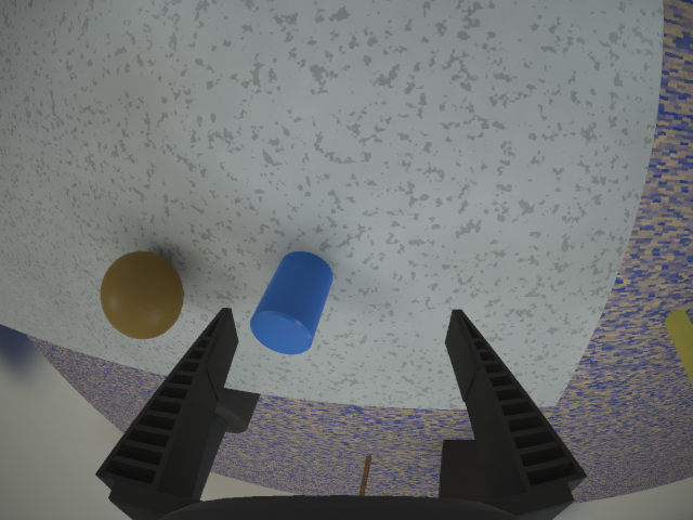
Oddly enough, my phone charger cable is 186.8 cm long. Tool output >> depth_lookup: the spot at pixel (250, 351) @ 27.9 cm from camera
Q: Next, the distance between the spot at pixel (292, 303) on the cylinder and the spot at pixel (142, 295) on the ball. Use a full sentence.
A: The segment joining the spot at pixel (292, 303) on the cylinder and the spot at pixel (142, 295) on the ball has a length of 9.9 cm.
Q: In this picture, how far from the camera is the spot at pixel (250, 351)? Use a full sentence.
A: Seen from the camera, the spot at pixel (250, 351) lies at a depth of 27.9 cm.
